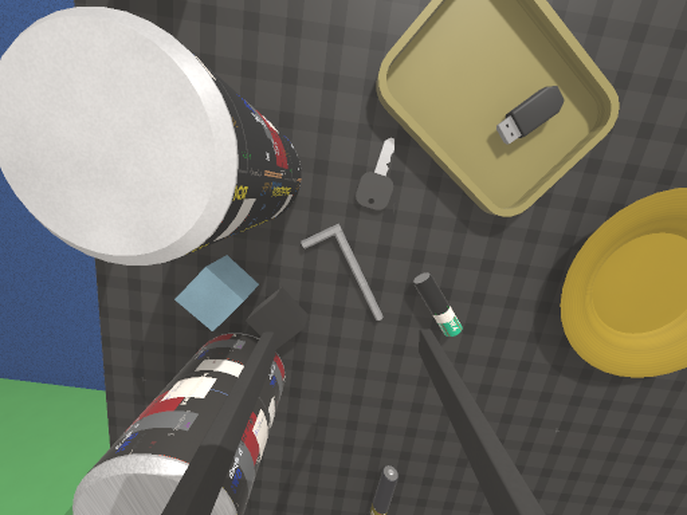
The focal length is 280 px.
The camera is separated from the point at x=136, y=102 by 0.07 metres.
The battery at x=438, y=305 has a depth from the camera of 0.2 metres.
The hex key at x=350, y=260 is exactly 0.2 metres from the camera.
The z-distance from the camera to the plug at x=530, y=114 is 0.17 metres.
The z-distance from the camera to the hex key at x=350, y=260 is 0.2 metres.
